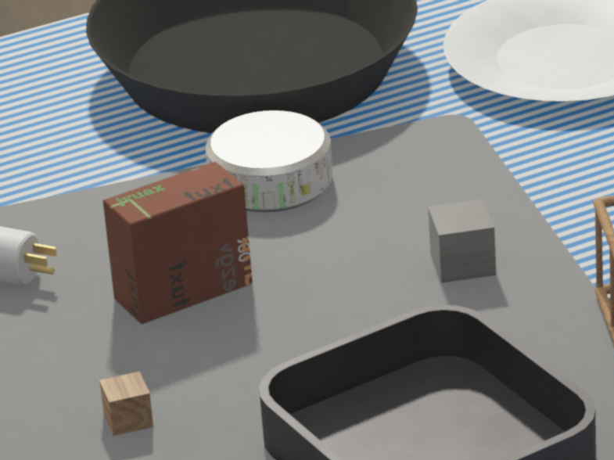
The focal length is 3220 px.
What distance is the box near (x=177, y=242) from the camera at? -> 2.05m
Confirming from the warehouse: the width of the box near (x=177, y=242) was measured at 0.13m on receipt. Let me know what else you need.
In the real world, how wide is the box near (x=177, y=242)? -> 0.13m
